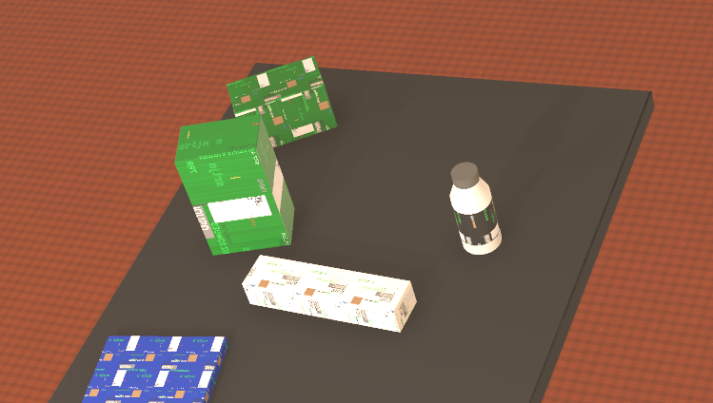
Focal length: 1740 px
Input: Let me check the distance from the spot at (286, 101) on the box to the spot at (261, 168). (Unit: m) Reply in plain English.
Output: It comes to 0.2 m.
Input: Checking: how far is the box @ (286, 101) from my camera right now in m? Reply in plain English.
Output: Approximately 2.16 m.
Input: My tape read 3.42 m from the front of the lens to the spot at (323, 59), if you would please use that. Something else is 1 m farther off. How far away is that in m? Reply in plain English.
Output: Going by the figure you gave, it's 4.42 m.
